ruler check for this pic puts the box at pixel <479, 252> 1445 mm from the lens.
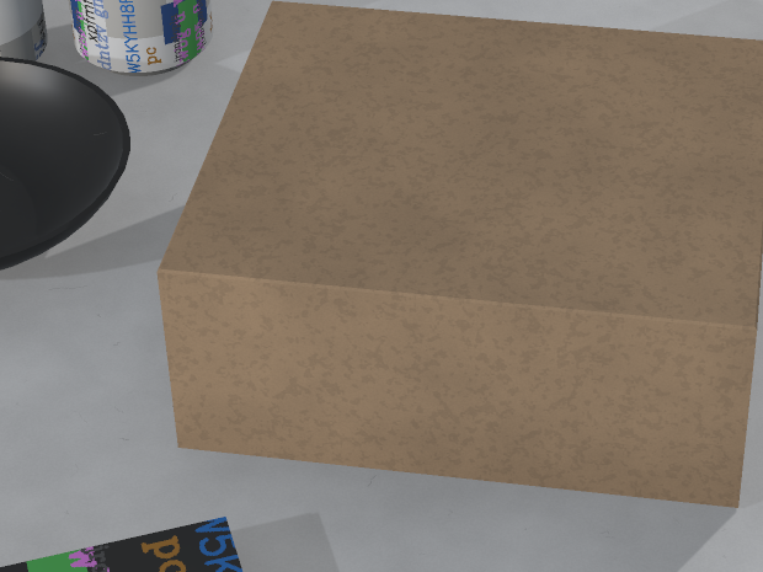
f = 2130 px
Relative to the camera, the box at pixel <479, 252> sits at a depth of 1445 mm.
